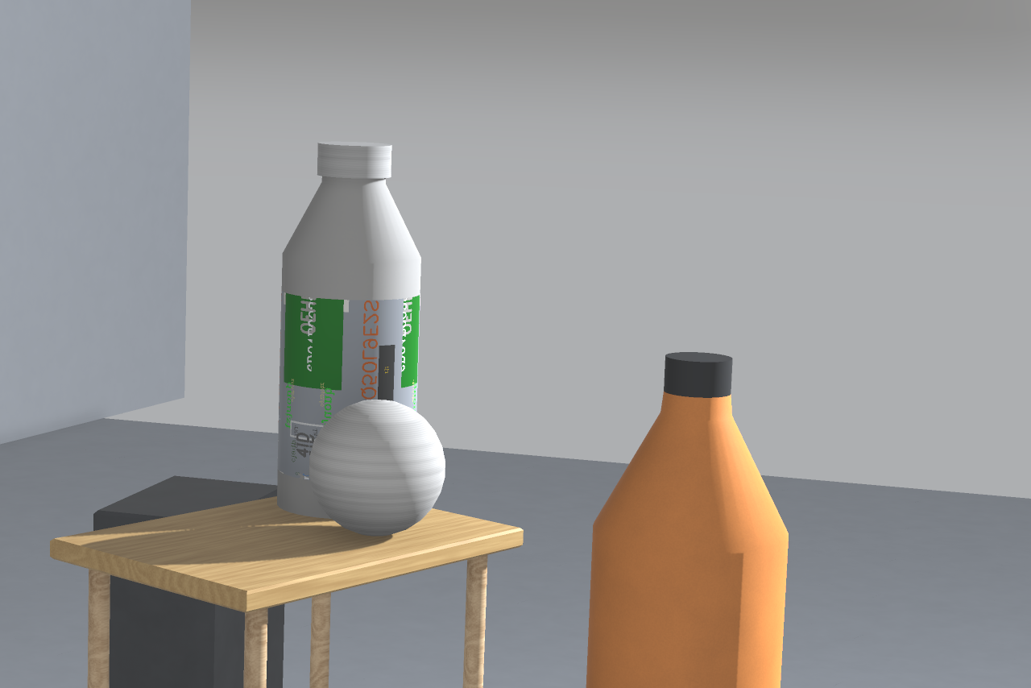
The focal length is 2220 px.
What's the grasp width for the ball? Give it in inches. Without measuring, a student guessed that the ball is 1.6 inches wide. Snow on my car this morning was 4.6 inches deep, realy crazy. about 2 inches
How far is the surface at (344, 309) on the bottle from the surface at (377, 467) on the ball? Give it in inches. about 3 inches
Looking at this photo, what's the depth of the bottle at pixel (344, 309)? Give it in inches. about 34.8 inches
